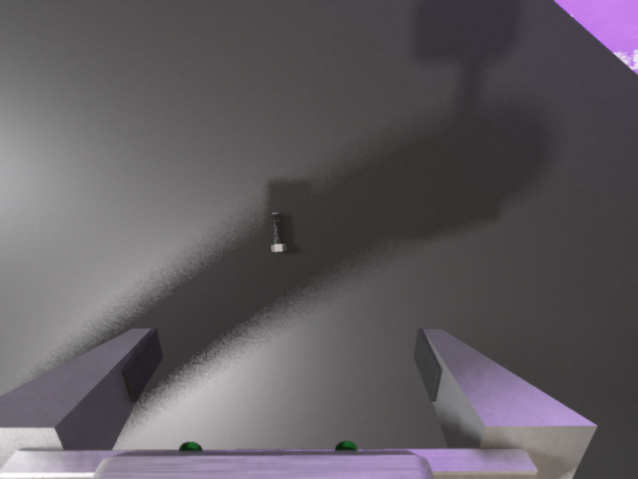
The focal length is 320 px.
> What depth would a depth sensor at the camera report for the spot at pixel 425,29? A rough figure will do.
about 23 centimetres
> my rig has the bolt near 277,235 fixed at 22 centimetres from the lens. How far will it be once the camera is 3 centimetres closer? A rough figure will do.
19 centimetres
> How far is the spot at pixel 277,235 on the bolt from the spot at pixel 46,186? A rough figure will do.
about 16 centimetres
